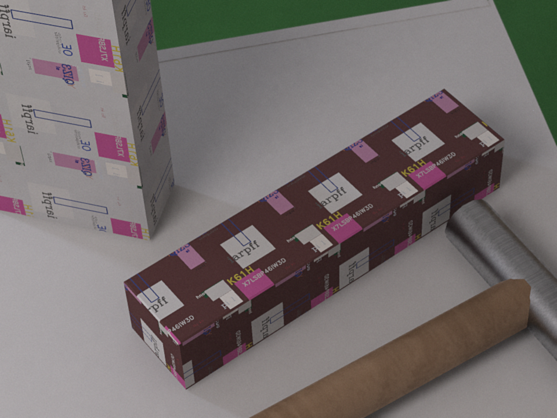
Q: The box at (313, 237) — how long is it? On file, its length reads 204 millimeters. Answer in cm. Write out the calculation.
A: Real size = 20.4 cm (given)
Answer: 20.4 cm
